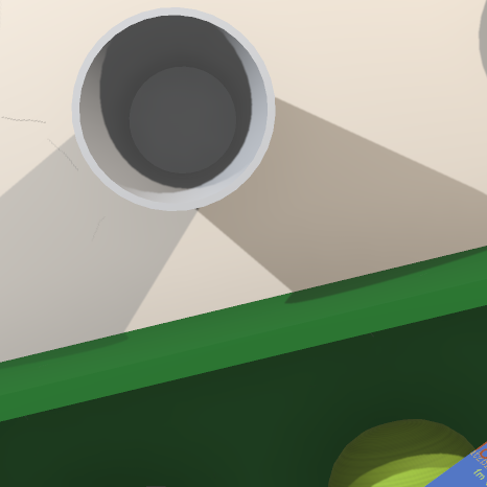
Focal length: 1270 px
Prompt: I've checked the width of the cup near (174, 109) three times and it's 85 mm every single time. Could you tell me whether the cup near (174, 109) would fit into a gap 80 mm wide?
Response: No.

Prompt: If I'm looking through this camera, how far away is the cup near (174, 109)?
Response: Approx. 634 mm.

